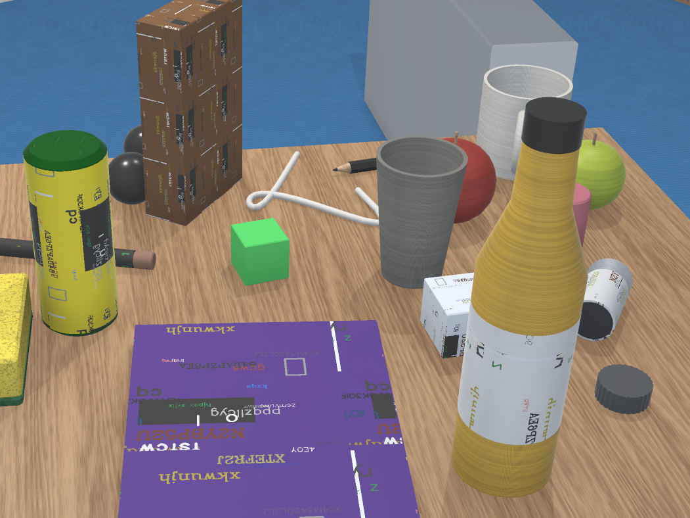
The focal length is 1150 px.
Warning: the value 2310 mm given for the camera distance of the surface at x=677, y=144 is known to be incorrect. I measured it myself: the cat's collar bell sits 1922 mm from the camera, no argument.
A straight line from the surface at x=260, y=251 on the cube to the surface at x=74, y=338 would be 147 mm long.
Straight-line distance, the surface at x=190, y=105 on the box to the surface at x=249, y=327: 194 mm.
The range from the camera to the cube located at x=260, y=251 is 833 mm.
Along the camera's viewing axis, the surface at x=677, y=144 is 2749 mm out.
